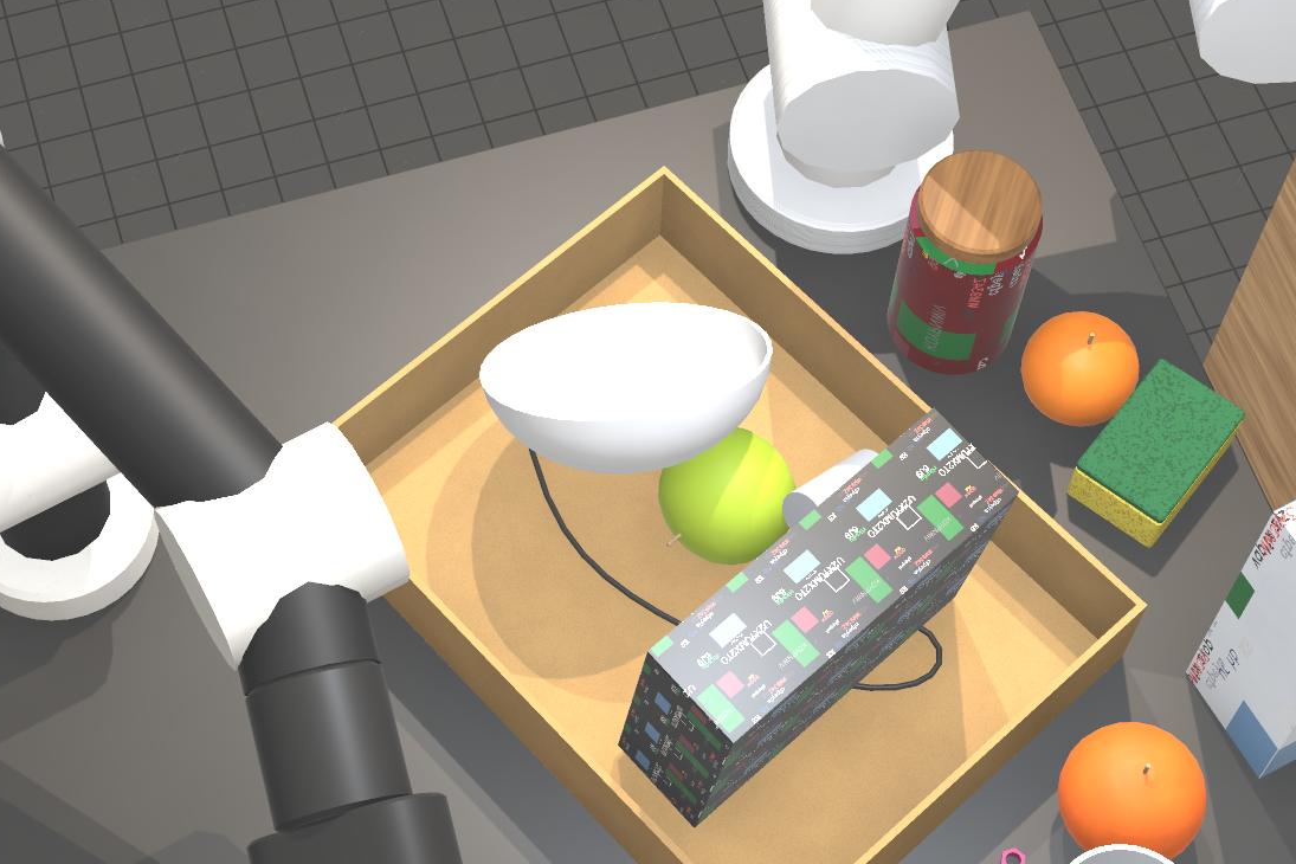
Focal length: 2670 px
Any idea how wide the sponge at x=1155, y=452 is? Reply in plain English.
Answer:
In reality, the sponge at x=1155, y=452 is 0.06 metres wide.
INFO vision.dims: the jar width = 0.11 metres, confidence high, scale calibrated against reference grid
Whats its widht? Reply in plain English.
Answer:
The width across the jar works out to 0.11 metres.
